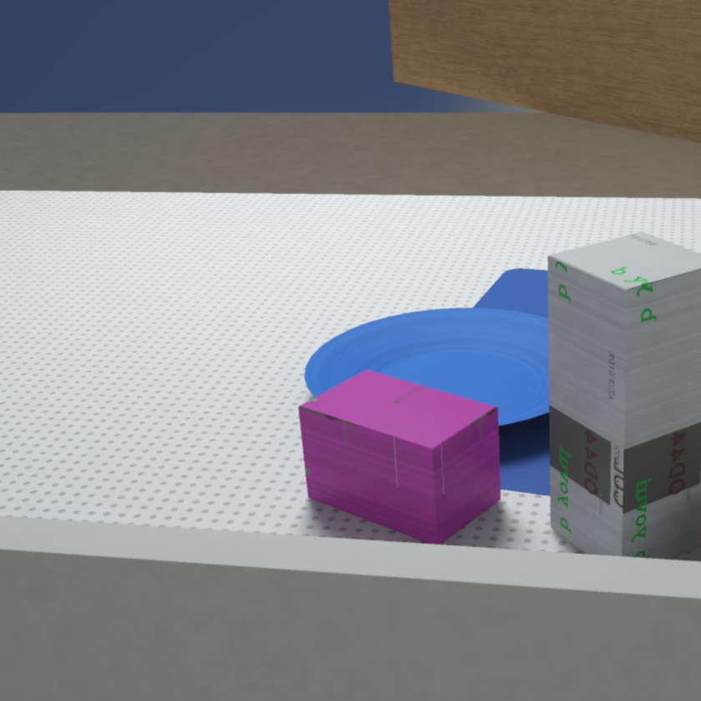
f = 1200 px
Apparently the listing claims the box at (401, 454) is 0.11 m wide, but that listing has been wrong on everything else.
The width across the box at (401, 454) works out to 0.1 m.
